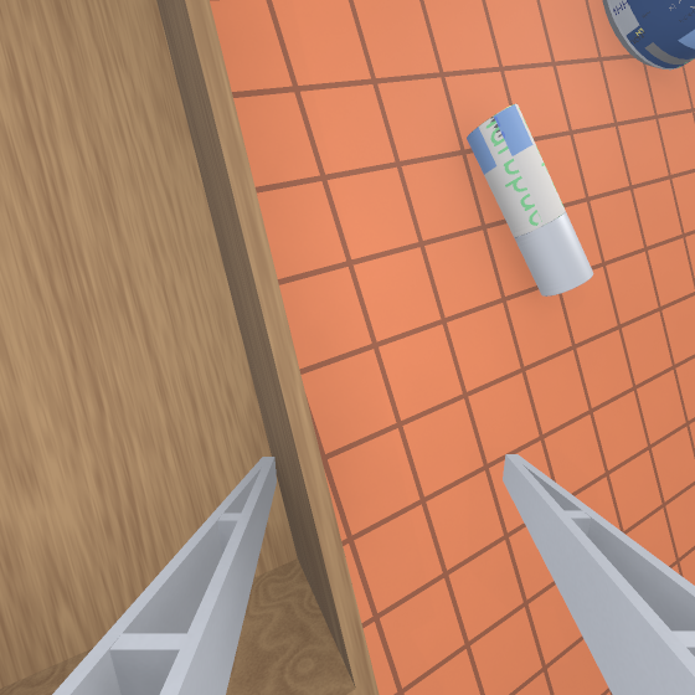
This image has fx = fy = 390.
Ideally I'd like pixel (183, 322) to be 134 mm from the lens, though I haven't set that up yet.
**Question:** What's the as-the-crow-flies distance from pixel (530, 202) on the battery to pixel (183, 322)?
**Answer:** 118 mm

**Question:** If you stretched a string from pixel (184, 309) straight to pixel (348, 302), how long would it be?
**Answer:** 49 mm

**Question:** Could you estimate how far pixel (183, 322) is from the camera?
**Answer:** 105 mm

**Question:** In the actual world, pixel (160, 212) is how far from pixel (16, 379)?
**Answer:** 54 mm

